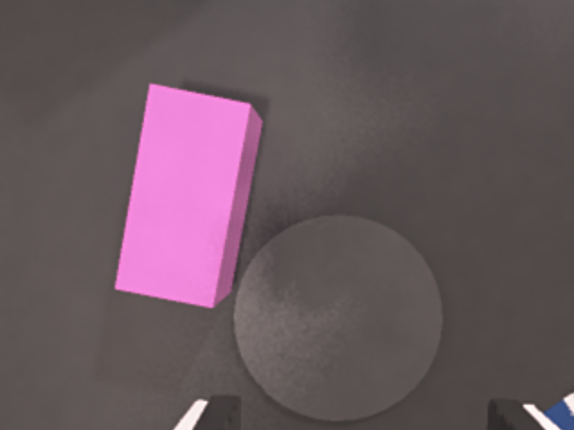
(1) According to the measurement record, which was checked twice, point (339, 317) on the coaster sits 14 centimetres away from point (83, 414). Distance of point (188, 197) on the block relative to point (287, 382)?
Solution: 10.9 centimetres
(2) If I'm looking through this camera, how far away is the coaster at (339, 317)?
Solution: 29.9 centimetres
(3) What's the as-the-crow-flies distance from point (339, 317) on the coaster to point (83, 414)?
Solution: 14 centimetres
